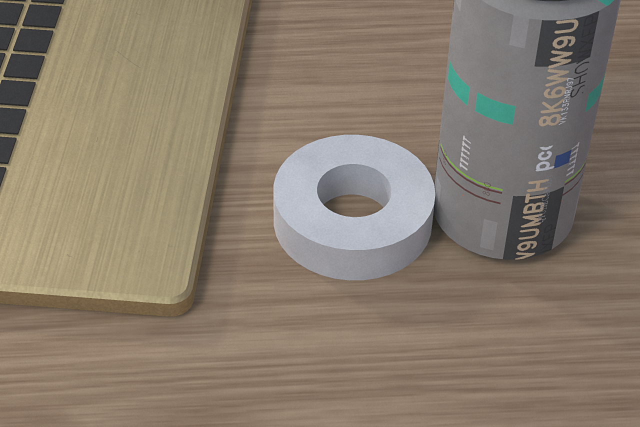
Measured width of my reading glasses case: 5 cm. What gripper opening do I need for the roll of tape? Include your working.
Depth ≈ 59.9 cm
Edges: (273, 207), (433, 207)
Span in the image = 433 − 273 = 160 px
Focal length ≈ 1420 px
True span = depth × span in the image / focal length = 59.9 × 160 / 1420 = 6.7 cm
